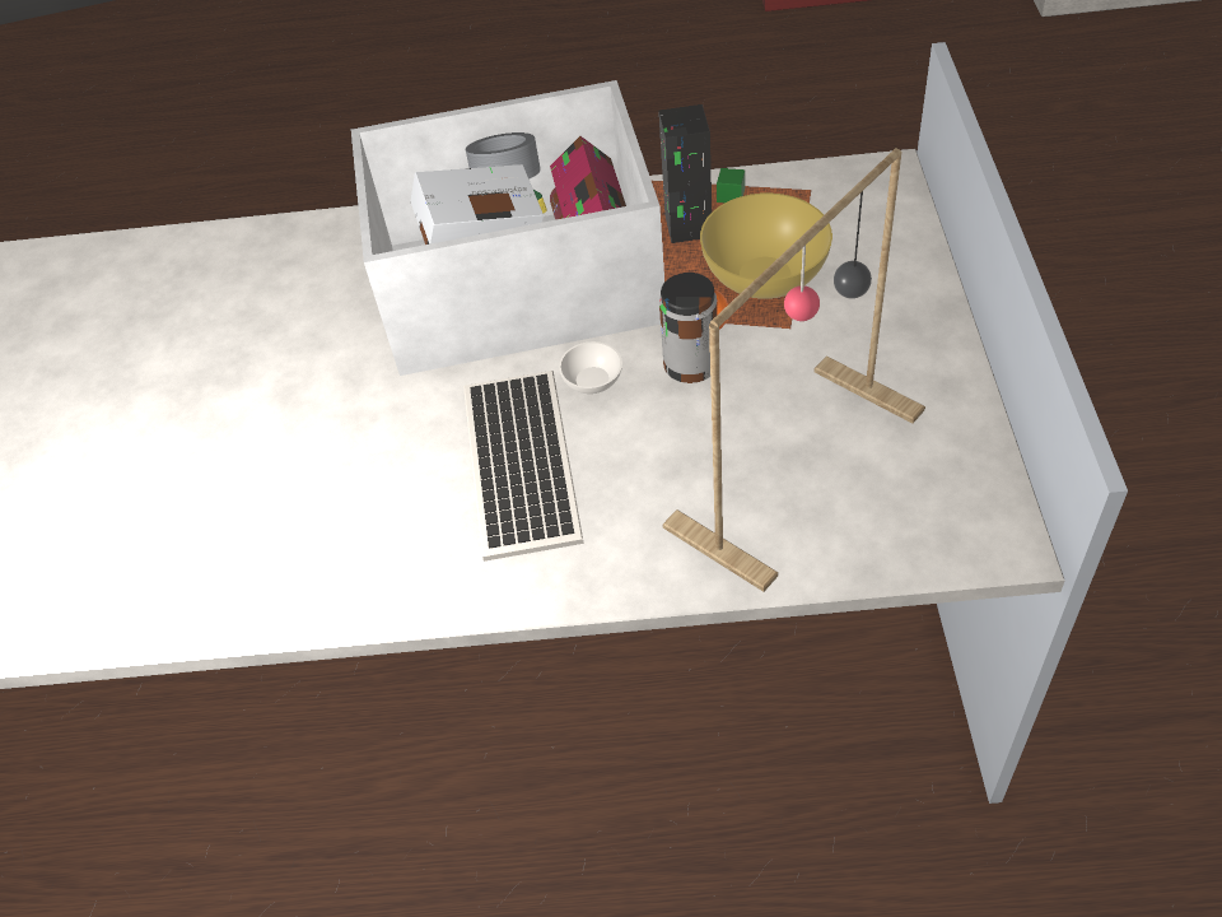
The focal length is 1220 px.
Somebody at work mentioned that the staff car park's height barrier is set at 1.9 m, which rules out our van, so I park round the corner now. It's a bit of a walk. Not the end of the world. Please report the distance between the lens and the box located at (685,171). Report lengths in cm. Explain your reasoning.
True size ~ 7.0 cm
Edge pixels: (663, 175), (710, 172)
Size in pixels = sqrt((710 - 663)**2 + (175 - 172)**2) = 47 px
Depth = focal length * true size / size in pixels = 1220 * 7.0 / 47 = 181.7 cm
